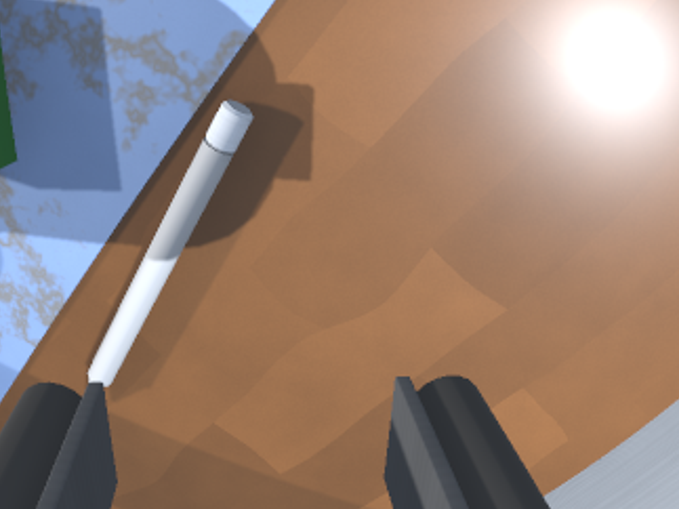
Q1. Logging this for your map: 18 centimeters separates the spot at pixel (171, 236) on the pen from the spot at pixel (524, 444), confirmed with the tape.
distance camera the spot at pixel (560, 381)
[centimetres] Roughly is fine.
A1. It's 26 centimeters away.

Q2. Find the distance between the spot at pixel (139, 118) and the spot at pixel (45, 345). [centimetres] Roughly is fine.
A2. I get 13 centimeters.

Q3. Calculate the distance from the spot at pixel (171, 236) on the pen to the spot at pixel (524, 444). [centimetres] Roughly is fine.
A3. It comes to 18 centimeters.

